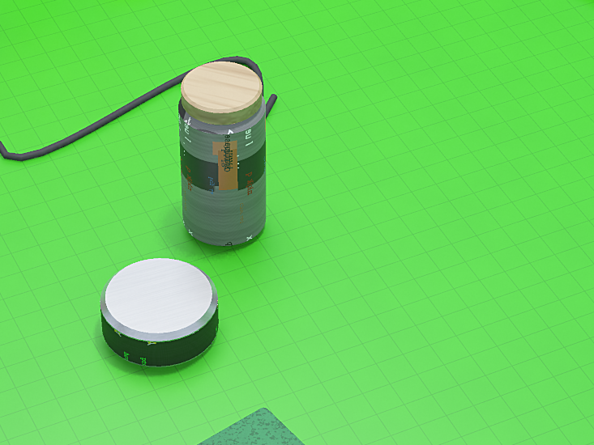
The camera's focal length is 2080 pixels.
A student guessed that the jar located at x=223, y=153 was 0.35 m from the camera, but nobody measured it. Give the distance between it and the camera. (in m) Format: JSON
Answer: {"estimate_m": 1.52}
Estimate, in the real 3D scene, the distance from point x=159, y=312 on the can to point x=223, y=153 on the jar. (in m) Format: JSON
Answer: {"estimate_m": 0.13}
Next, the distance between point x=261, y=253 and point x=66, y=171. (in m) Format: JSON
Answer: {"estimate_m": 0.18}
